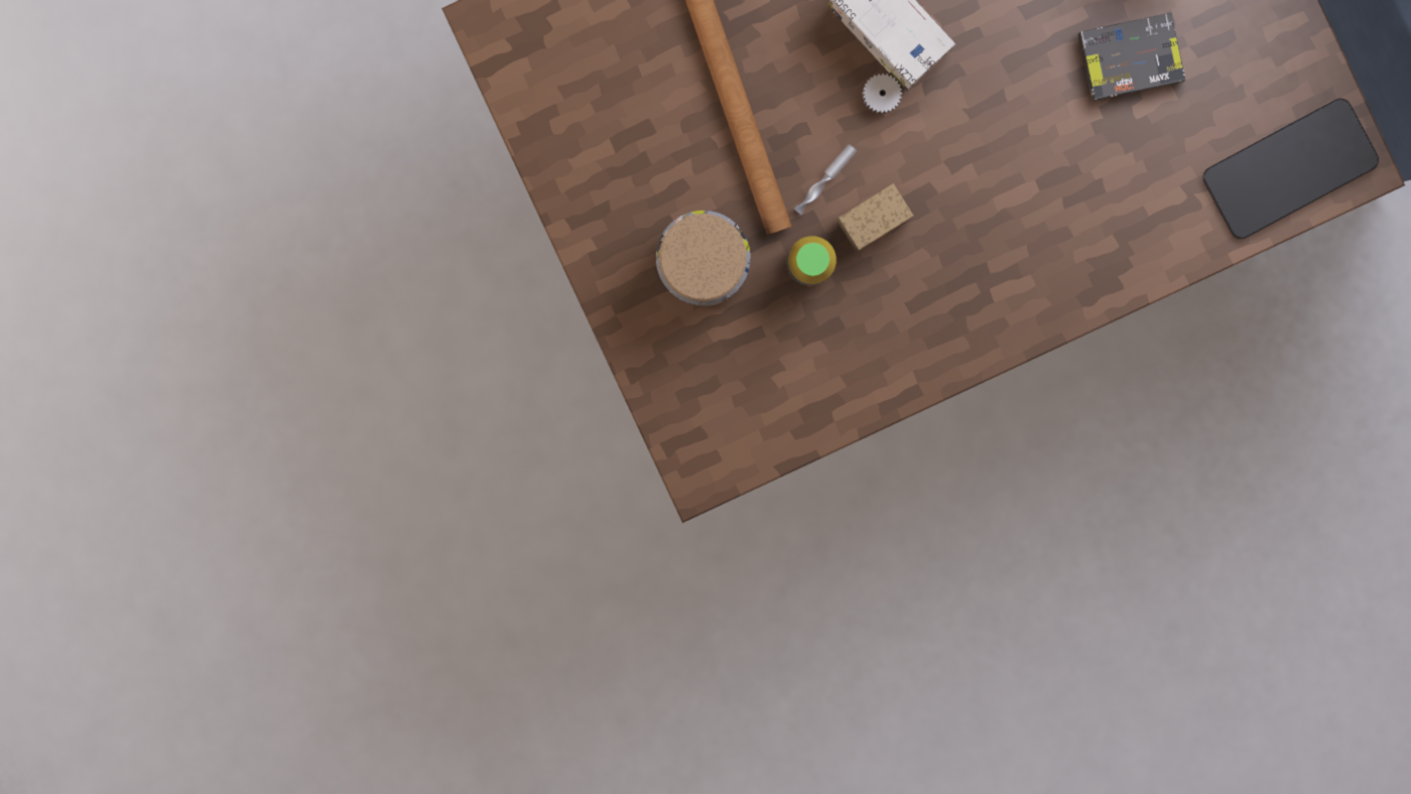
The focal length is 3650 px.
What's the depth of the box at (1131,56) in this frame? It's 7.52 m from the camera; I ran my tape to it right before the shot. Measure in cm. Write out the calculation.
Distance from the camera = 752.0 cm (as stated)
No estimate is needed, so the answer is 752.0 cm.
